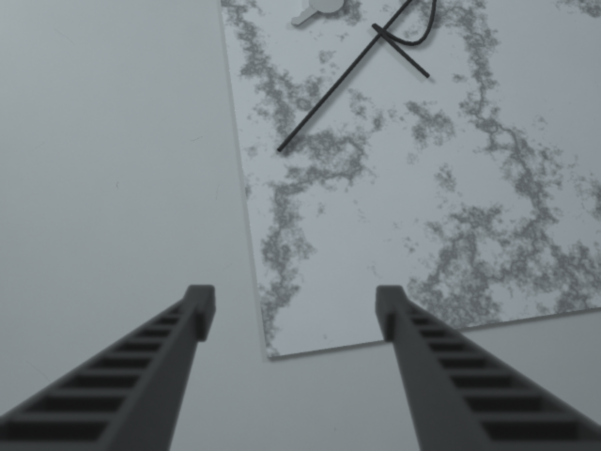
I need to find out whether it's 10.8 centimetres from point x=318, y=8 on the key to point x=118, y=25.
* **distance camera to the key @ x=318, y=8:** 37.7 centimetres
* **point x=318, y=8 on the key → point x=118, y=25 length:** 14.3 centimetres
